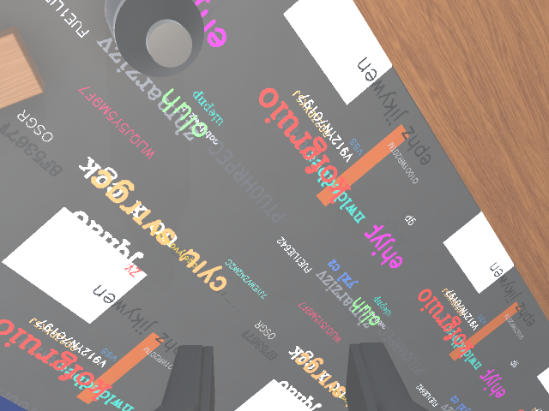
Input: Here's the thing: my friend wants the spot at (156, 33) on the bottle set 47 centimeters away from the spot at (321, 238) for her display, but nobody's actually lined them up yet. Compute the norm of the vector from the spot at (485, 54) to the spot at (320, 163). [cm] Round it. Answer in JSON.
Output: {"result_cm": 123}
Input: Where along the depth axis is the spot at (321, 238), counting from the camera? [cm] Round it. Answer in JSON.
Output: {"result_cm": 69}
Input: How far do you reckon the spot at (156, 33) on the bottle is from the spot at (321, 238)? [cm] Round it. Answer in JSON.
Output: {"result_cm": 37}
